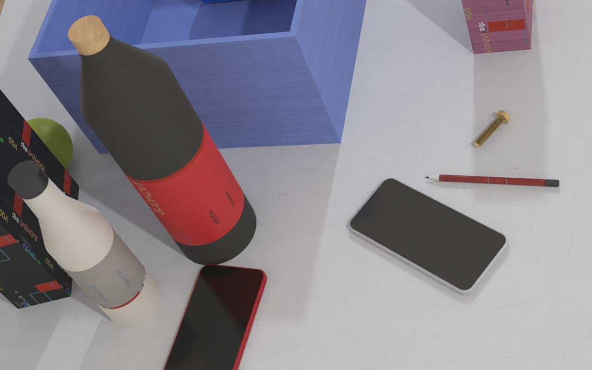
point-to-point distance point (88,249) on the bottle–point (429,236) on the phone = 12.8 inches
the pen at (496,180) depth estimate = 38.2 inches
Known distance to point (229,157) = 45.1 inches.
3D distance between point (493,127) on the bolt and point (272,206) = 10 inches
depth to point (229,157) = 45.1 inches
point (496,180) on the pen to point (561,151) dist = 2.9 inches
